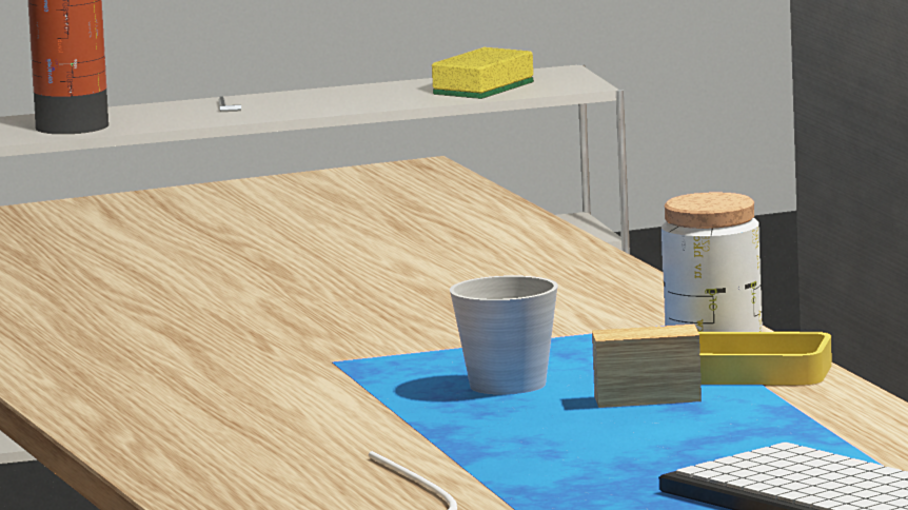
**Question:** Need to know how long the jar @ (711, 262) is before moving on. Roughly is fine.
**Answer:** 11 centimetres.

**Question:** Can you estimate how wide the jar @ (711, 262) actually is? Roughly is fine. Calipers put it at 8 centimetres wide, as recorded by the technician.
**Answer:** 8 centimetres.

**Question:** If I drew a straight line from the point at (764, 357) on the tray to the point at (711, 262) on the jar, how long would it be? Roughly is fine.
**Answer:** 12 centimetres.

